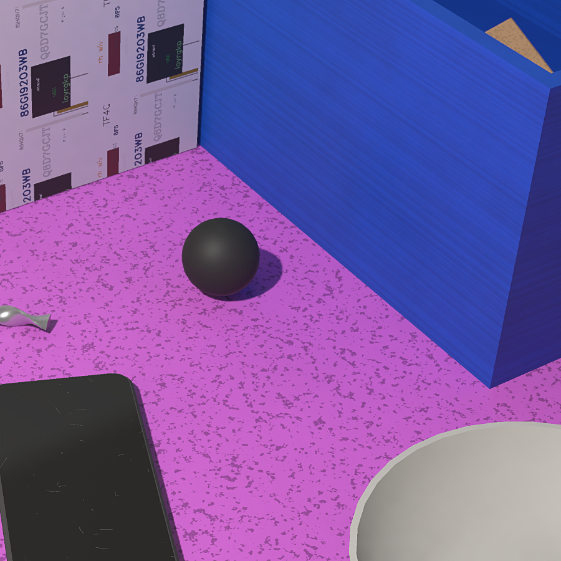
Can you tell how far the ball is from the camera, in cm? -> Roughly 79.6cm
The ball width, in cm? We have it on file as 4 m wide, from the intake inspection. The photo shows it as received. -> That 4 m doesn't fit this picture. I'd estimate 4cm.
